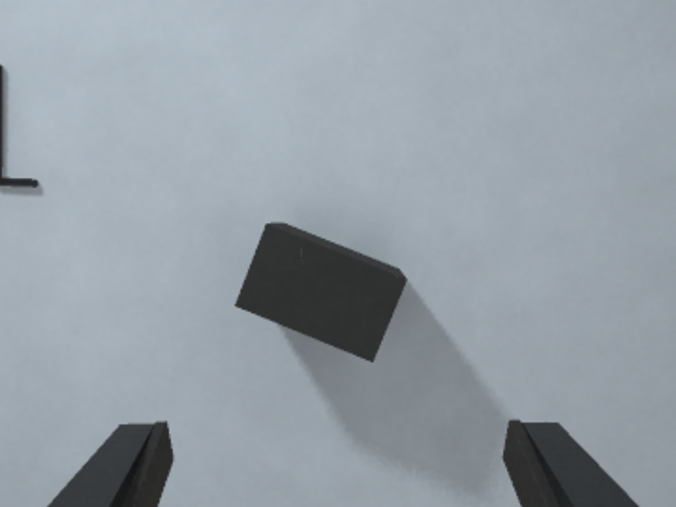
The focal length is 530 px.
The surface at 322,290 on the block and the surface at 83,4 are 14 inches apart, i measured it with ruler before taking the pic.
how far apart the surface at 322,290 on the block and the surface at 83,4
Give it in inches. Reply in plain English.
Straight line: 14 inches.

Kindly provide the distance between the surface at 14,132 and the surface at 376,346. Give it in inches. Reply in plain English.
15.8 inches

